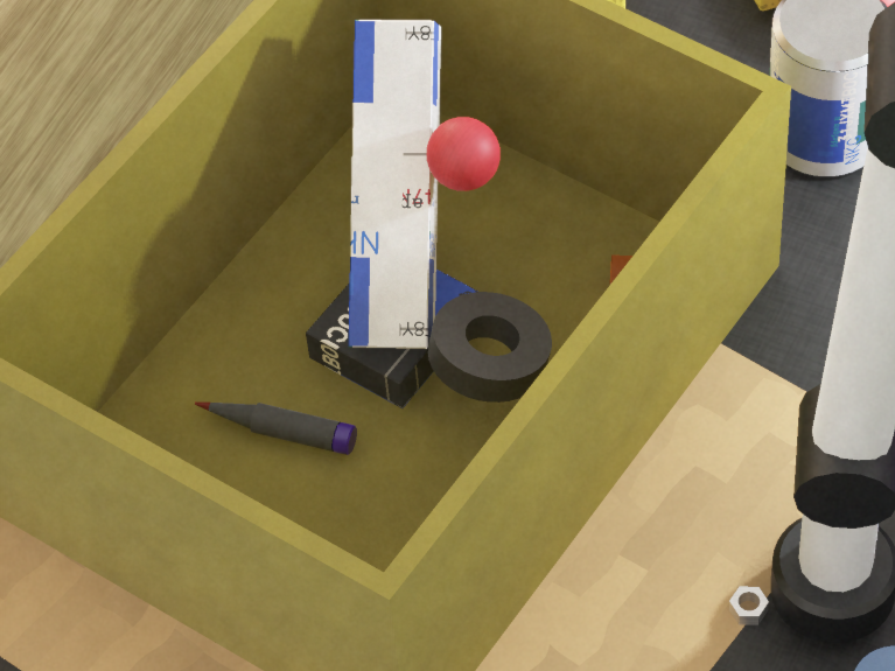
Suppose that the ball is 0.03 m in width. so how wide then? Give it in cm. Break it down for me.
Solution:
Real size = 3.0 cm (as stated)
So the width is 3.0 cm.
